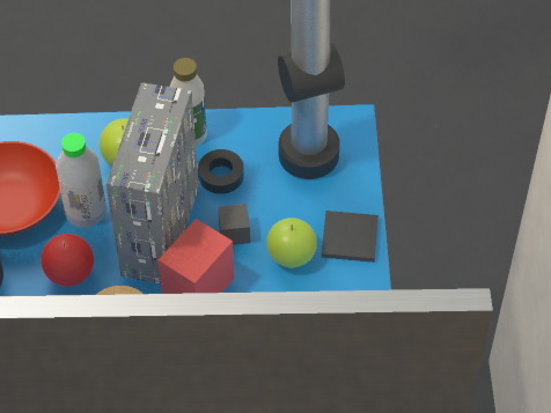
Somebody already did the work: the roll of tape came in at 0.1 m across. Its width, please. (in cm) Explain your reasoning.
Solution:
Real size = 10.0 cm (as stated)
So the width is 10.0 cm.
